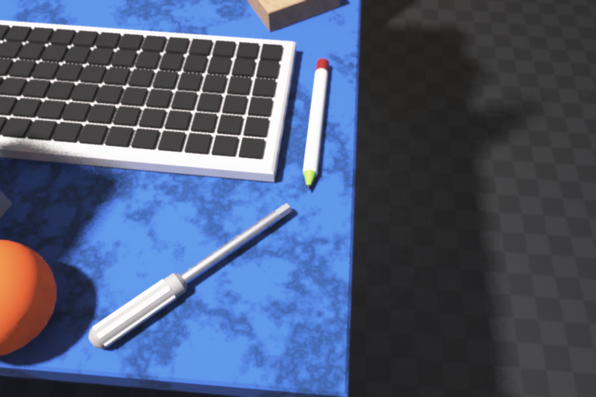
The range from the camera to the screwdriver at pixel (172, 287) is 31.1 centimeters.
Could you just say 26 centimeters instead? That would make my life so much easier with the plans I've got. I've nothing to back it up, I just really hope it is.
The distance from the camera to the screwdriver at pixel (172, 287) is 31.1 centimeters.
